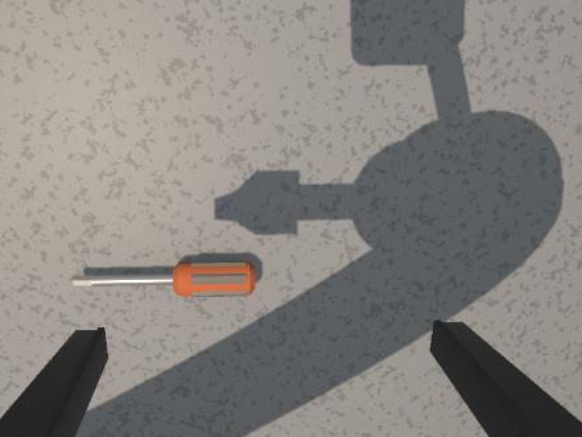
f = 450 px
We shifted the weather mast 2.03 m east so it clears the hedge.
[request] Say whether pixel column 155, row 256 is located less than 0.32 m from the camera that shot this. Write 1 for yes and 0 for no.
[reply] 1
